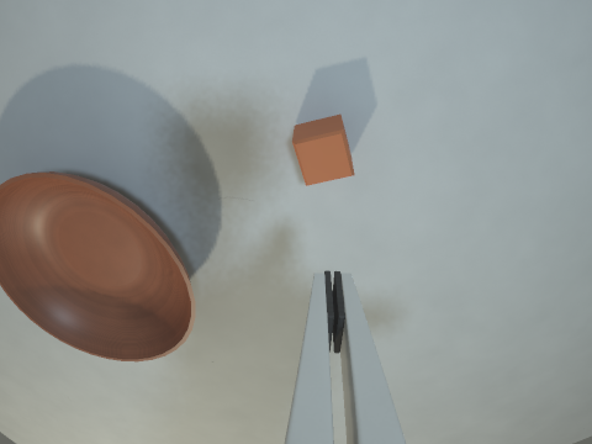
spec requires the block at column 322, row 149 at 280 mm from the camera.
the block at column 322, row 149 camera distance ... 202 mm.
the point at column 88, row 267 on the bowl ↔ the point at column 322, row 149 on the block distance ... 213 mm.
